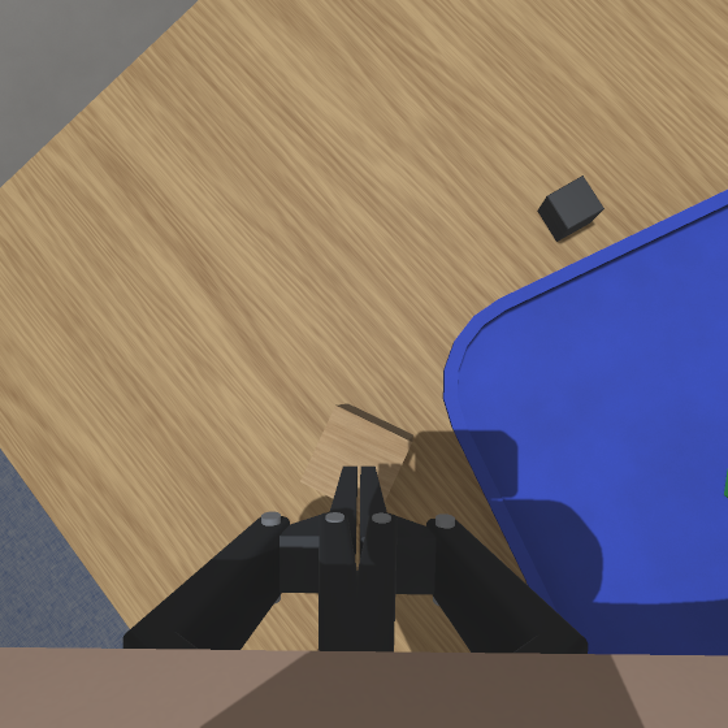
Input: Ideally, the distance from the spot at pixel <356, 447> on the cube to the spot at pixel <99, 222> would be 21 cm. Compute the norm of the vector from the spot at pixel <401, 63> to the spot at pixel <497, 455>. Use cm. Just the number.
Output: 25.4
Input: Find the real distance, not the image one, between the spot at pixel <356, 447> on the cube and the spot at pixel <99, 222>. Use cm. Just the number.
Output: 23.6
